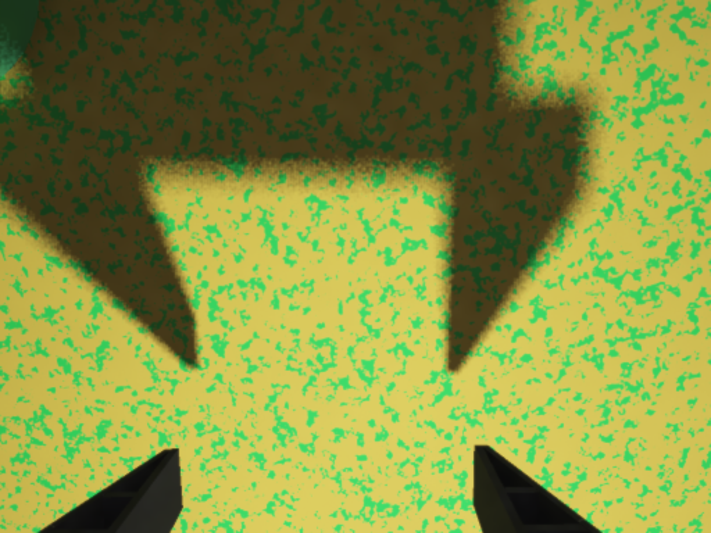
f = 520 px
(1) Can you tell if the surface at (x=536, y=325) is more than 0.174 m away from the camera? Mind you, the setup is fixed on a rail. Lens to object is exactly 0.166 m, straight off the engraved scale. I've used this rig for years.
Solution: No.
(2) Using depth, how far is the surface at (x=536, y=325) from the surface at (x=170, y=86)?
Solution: Around 0.137 m.
